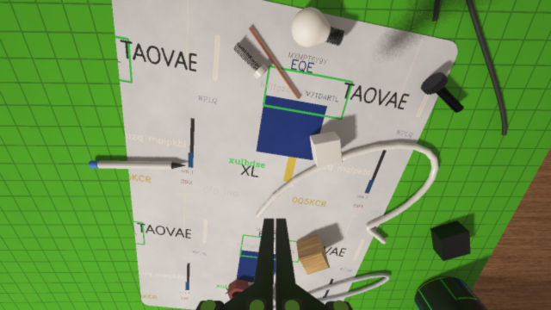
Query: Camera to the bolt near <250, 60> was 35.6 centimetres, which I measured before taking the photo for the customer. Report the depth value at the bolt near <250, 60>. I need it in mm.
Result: No need to estimate: it's 356 mm.
